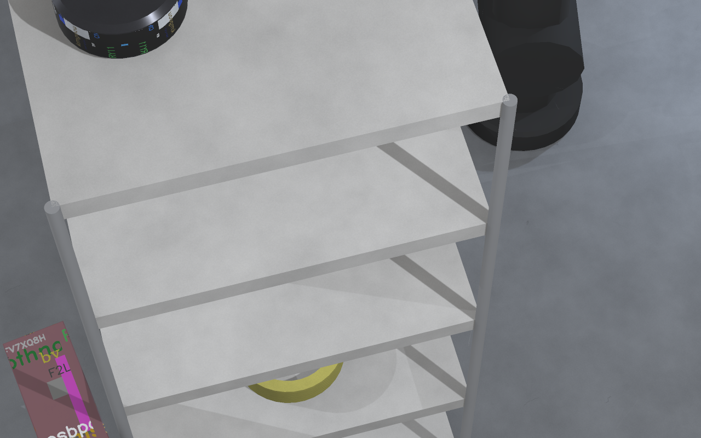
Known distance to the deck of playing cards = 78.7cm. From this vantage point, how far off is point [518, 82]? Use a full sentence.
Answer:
The camera sees point [518, 82] at a depth of 171.5cm.
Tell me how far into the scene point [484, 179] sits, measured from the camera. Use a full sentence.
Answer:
Seen from the camera, point [484, 179] lies at a depth of 179.6cm.
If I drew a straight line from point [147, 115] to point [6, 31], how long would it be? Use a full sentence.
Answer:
In the real scene, point [147, 115] and point [6, 31] are separated by 86.6cm, point to point.
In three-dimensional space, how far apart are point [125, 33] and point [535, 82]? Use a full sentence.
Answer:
The direct distance between point [125, 33] and point [535, 82] works out to 72.3cm.
